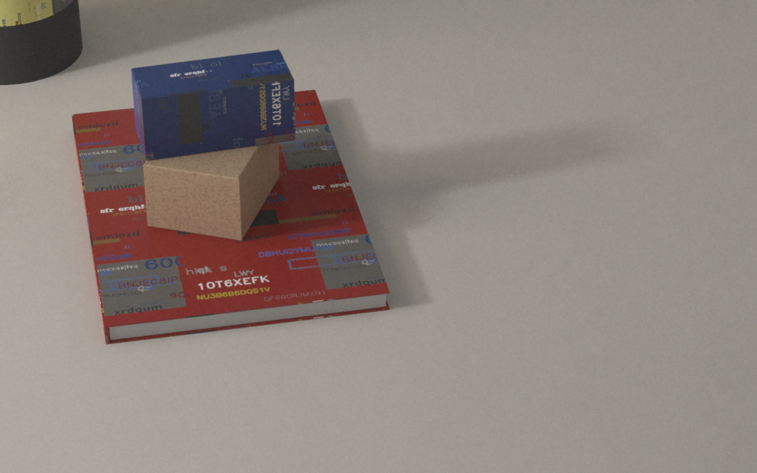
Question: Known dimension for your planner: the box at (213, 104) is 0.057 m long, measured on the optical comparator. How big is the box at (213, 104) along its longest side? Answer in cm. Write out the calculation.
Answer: Real size = 5.7 cm (from the question)
There's nothing to calculate: the length is 5.7 cm.
